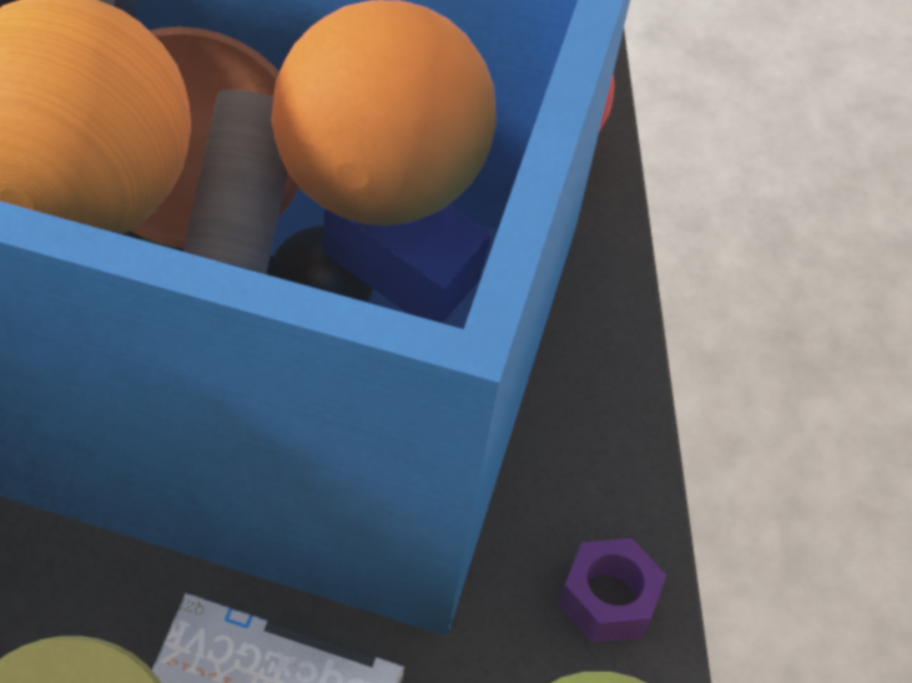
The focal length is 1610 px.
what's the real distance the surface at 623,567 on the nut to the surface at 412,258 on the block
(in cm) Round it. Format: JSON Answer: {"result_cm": 14}
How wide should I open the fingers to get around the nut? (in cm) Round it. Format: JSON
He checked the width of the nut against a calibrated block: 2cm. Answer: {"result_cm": 2}
